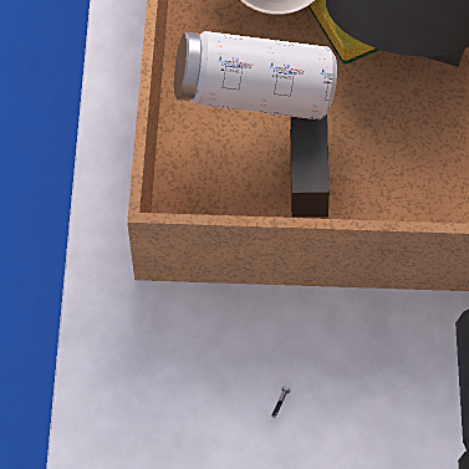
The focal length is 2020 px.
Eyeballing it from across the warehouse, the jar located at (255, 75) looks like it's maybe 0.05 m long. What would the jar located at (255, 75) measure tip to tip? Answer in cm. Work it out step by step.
Distance from the camera ≈ 197.1 cm
Edges: (176, 65), (335, 85)
Size in the image = √((335 − 176)² + (85 − 65)²) = 160 px
Actual size = distance from the camera × size in the image / focal length = 197.1 × 160 / 2020 = 15.6 cm
